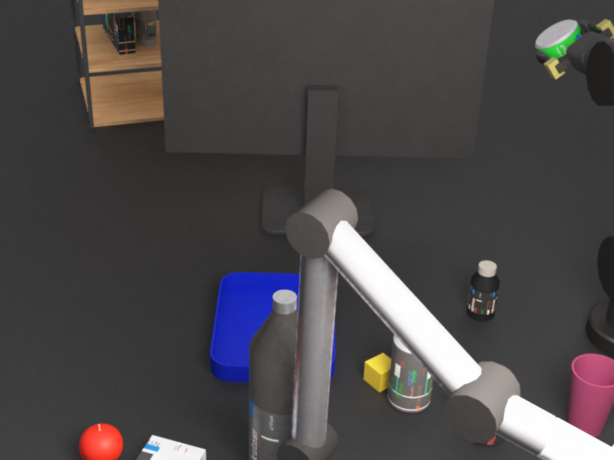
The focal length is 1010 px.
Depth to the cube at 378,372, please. It's 1.56 m away.
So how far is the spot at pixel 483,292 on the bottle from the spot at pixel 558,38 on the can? 0.49 m or so.
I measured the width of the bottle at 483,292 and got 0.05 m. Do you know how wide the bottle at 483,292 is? 0.05 m
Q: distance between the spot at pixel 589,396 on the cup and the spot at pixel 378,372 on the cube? I get 0.34 m.
